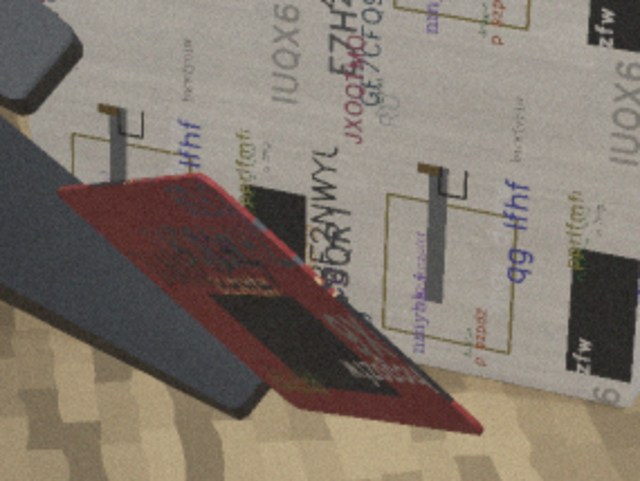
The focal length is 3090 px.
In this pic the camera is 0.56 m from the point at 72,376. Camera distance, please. 0.56 m
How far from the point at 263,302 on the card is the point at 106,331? 0.057 m
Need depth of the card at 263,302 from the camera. 0.346 m
